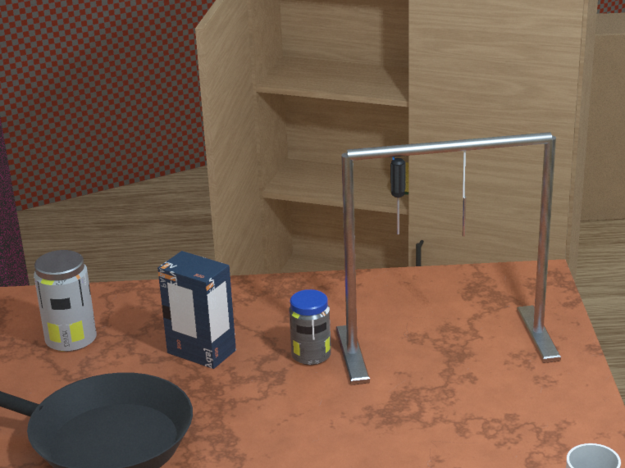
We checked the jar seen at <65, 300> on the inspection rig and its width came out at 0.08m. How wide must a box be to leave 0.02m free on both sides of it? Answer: 0.12m.
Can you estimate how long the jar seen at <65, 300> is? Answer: ~0.16m.
